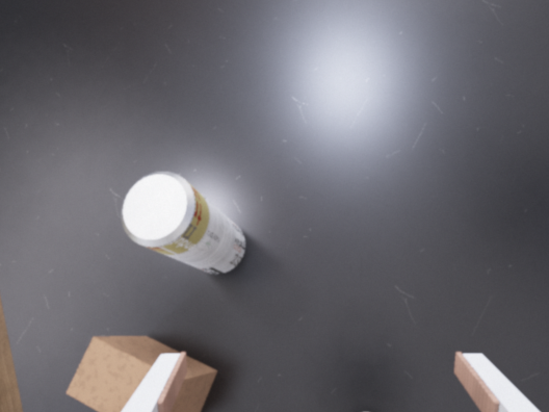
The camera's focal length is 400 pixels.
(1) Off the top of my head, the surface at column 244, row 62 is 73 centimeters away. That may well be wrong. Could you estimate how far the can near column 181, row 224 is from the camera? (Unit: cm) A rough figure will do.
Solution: Roughly 26 centimeters
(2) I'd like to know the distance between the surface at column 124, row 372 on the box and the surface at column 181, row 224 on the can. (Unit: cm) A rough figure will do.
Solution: Roughly 12 centimeters
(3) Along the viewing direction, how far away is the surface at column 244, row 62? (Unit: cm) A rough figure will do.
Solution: Roughly 45 centimeters
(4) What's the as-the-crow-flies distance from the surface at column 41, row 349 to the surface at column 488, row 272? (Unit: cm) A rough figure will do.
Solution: Roughly 43 centimeters
